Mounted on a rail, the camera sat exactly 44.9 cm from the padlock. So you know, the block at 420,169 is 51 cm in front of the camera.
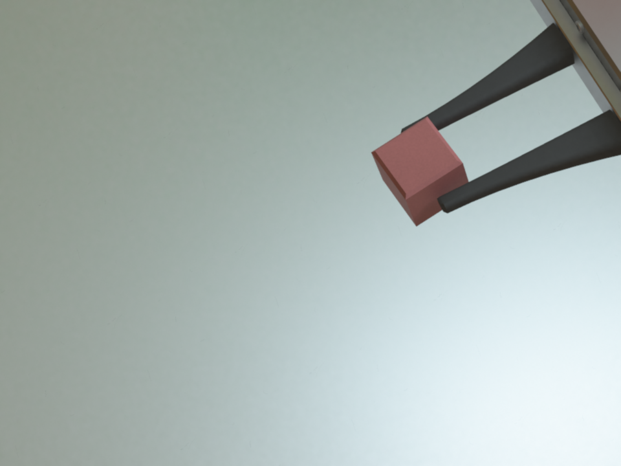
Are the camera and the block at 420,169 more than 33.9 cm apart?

yes

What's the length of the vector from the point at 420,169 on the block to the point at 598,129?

Straight line: 6.4 cm.

